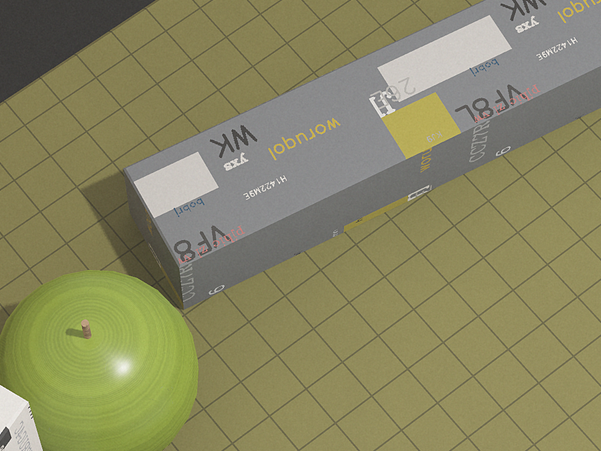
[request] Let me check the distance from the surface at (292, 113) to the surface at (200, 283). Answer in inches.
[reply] 2.7 inches
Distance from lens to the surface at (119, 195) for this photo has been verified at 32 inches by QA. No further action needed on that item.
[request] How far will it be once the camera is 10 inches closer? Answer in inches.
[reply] 22 inches
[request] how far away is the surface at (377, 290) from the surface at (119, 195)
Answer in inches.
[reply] 4 inches
